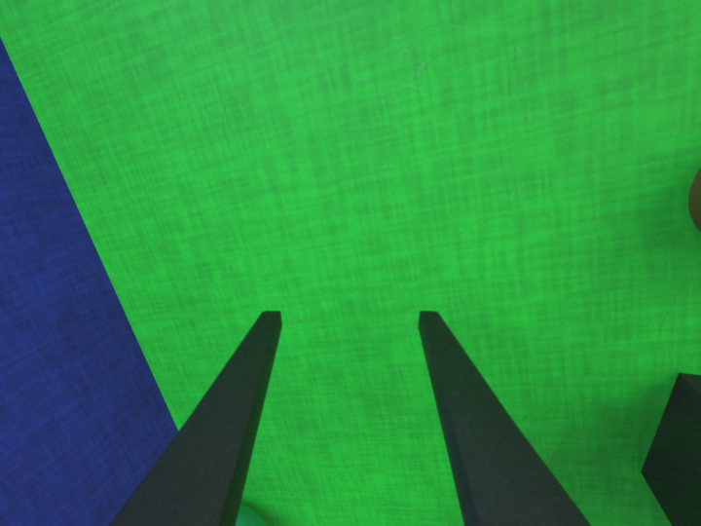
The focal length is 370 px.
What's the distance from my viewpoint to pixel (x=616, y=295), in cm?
14.1
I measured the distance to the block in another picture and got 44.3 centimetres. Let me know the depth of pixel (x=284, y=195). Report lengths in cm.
15.7
